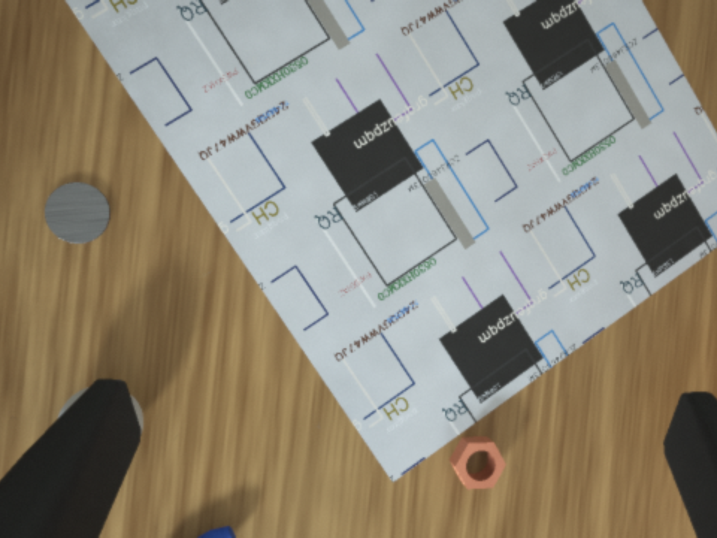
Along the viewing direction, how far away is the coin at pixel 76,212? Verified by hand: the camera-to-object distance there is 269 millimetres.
269 millimetres
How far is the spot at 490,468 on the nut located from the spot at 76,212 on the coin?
197 millimetres
